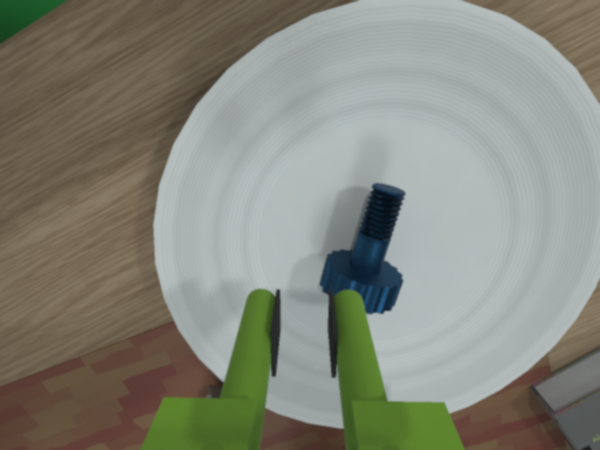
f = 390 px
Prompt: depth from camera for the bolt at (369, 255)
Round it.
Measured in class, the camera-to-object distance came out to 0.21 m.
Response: The depth is 0.21 m.

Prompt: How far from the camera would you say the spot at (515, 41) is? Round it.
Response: 0.19 m.

